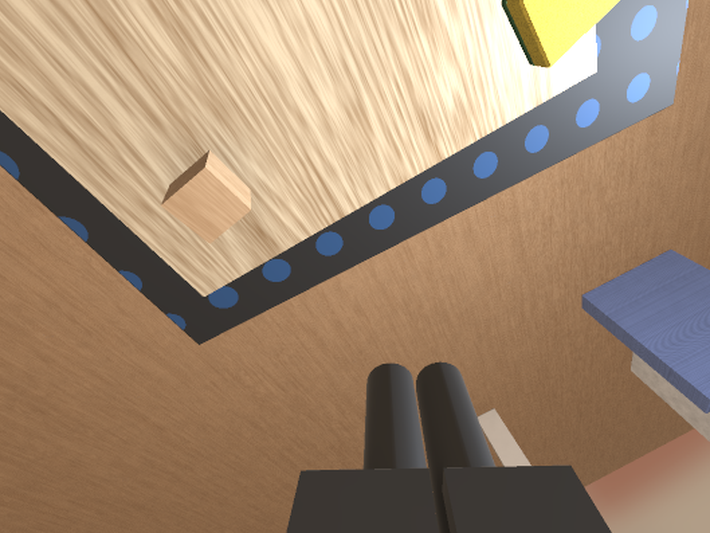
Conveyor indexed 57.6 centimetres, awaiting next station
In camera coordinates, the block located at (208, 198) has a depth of 26.5 centimetres.
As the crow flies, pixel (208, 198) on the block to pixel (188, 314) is 14.6 centimetres.
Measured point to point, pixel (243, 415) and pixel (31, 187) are 157.7 centimetres apart.
